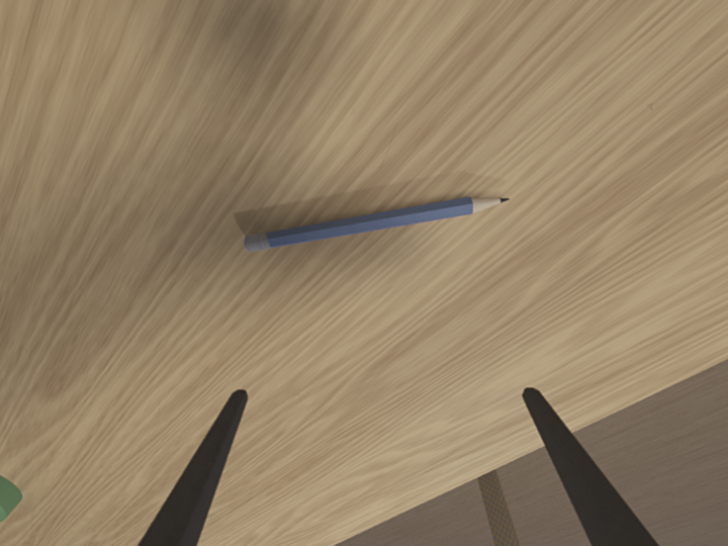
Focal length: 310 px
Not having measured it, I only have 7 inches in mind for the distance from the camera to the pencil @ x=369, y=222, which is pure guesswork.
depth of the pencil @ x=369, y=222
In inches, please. 6 inches
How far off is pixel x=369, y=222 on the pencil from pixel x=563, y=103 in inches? 4 inches
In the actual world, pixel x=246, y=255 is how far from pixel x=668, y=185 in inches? 9 inches
